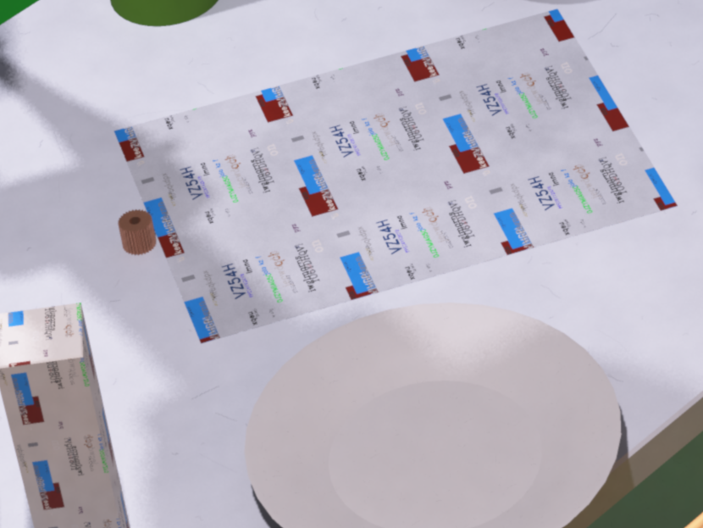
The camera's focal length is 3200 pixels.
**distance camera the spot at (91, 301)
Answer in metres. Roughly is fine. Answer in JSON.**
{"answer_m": 1.9}

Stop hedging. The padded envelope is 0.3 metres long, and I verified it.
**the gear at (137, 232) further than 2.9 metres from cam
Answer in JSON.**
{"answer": false}

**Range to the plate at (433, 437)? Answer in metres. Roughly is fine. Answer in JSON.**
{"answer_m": 1.8}

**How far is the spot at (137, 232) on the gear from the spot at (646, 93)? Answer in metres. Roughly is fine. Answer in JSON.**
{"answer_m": 0.3}

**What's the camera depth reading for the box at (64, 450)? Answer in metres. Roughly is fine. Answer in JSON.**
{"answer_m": 1.6}

